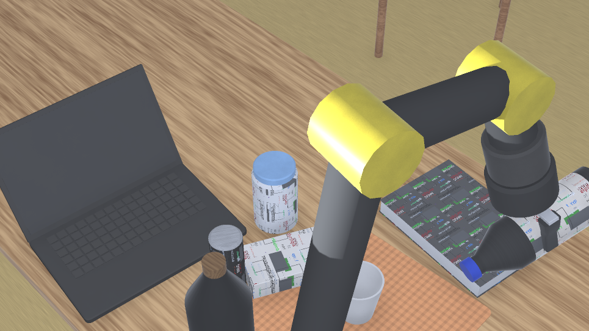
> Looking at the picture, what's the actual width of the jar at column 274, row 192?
Roughly 7.4 cm
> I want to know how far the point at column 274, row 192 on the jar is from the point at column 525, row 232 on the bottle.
Roughly 46.5 cm
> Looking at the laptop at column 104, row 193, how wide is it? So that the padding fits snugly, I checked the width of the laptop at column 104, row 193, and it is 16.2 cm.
16.2 cm
